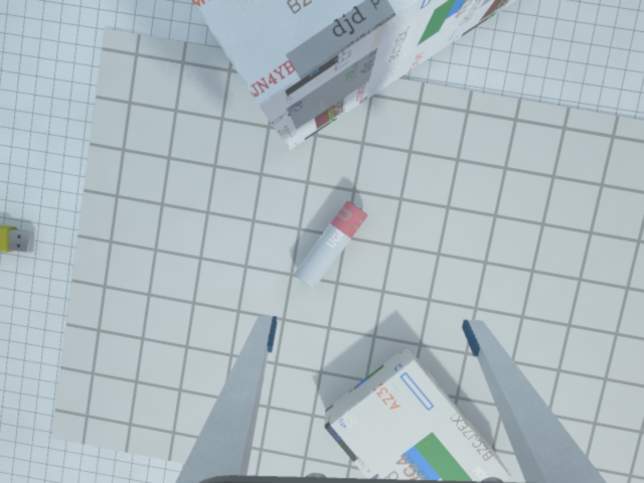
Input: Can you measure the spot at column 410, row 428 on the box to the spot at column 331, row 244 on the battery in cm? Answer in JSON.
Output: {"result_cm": 10.7}
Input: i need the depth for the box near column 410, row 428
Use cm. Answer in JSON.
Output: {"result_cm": 20.8}
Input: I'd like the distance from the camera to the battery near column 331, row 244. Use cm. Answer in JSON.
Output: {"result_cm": 20.8}
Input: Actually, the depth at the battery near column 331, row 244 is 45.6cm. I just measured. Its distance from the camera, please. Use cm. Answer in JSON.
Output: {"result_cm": 45.6}
